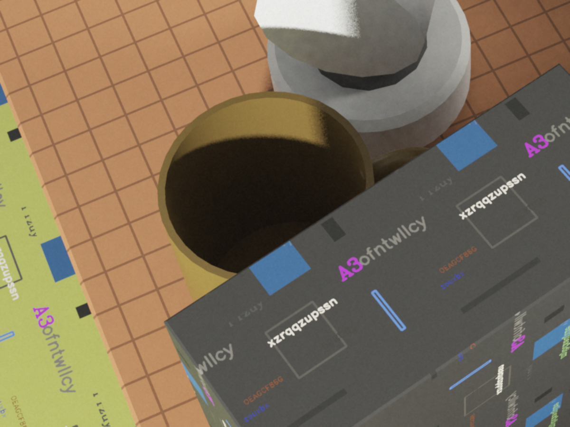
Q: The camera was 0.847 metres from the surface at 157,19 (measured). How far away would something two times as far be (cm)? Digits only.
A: 169.4
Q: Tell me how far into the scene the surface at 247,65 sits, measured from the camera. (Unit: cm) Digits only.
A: 82.7
